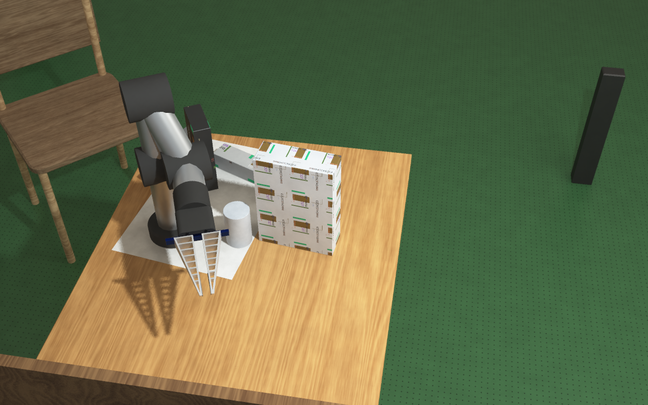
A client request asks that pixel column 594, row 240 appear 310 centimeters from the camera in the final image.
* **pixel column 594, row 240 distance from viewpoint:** 288 centimeters
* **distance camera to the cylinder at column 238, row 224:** 159 centimeters
